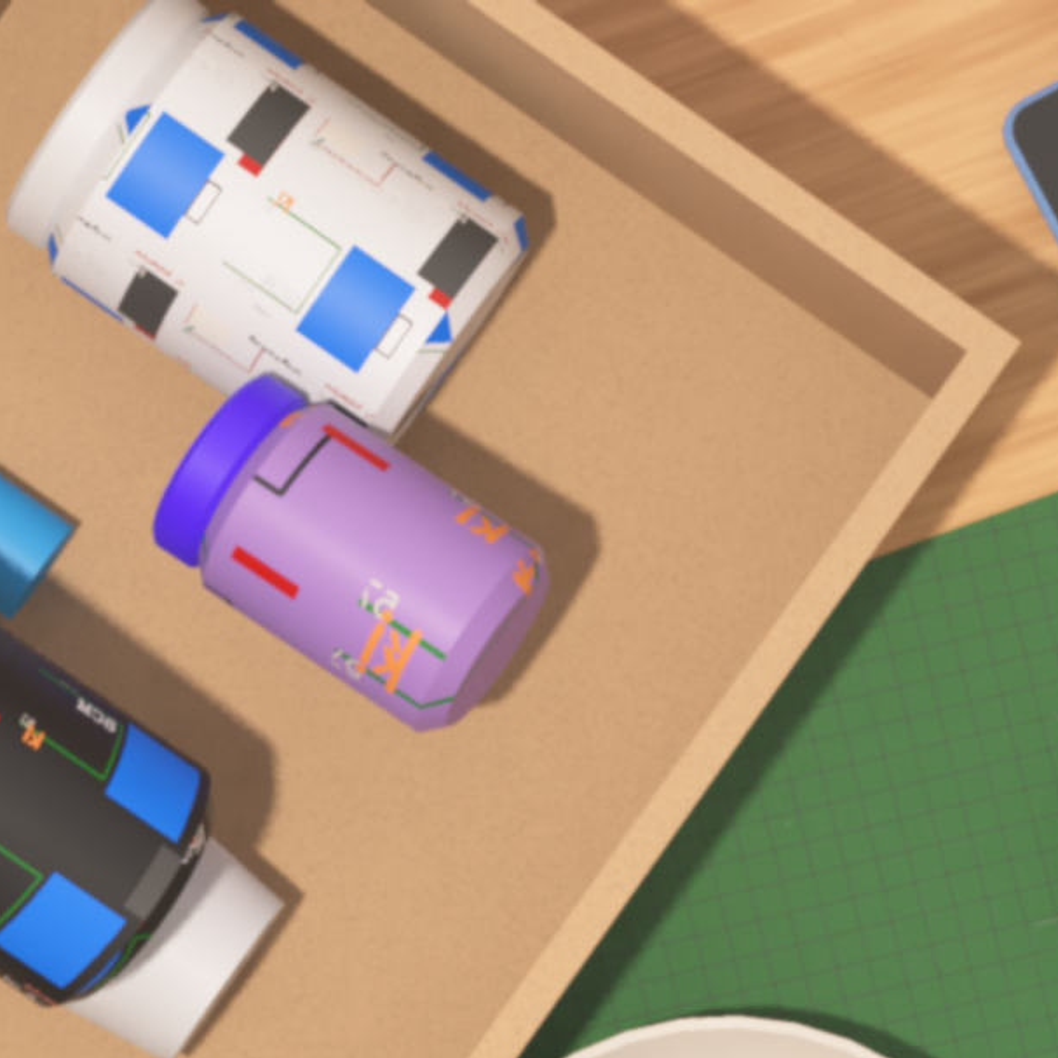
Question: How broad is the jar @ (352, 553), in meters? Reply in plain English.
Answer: About 0.06m.

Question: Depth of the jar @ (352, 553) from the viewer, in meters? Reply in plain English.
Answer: The depth is 2.22m.

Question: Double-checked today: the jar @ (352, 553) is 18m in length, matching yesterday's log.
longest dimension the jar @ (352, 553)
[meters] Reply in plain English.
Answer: I think there's been a mix-up: it looks like 0.1m, not 18m.

